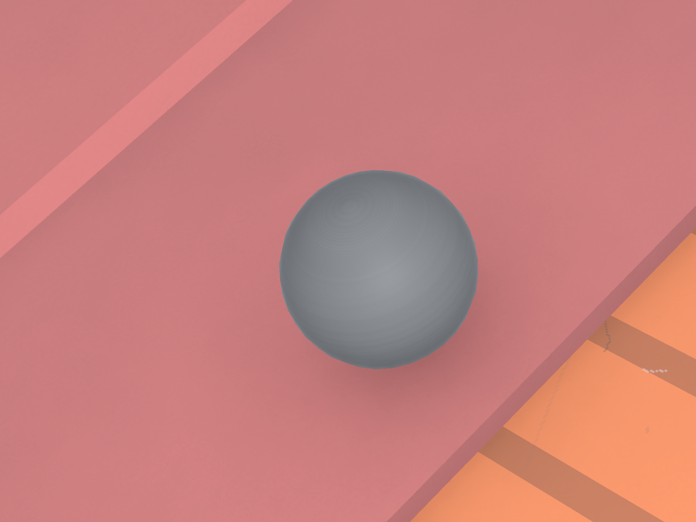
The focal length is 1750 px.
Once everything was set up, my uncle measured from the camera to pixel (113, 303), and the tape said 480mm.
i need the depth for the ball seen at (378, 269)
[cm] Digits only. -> 40.1
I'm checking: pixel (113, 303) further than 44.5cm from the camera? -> yes
